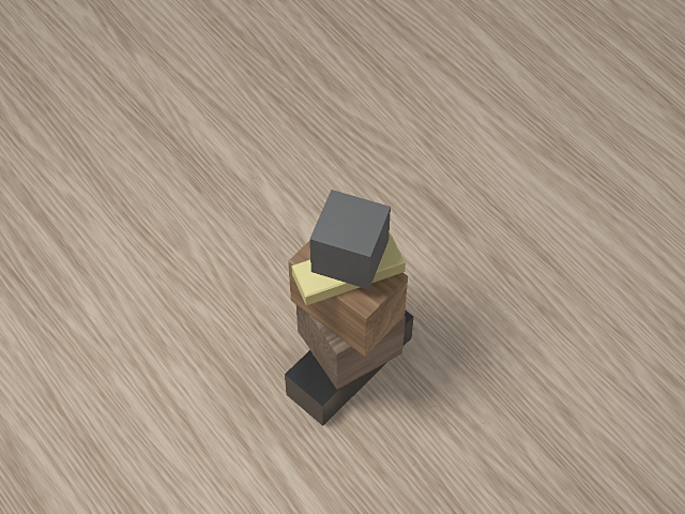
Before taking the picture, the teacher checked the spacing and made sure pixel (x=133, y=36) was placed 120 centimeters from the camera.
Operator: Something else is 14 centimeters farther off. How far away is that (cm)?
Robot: 134
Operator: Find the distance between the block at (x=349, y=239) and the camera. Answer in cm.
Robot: 83
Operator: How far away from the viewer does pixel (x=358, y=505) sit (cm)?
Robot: 95.2
